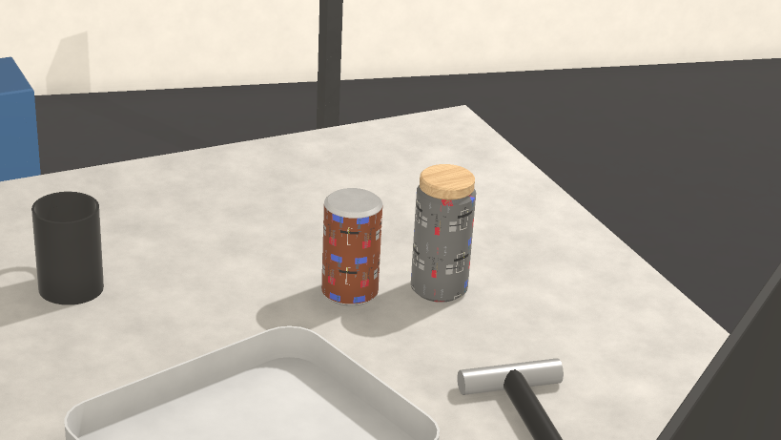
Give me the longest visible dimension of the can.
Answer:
0.4ft or so.
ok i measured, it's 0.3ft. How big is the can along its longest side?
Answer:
From what you told me, 0.3ft.
